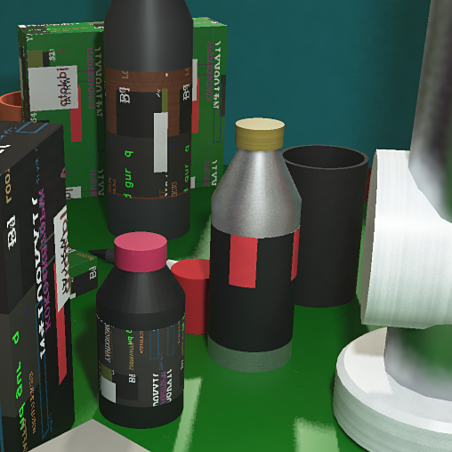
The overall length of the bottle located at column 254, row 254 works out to 16 cm.
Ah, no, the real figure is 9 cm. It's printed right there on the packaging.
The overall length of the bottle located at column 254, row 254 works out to 9 cm.
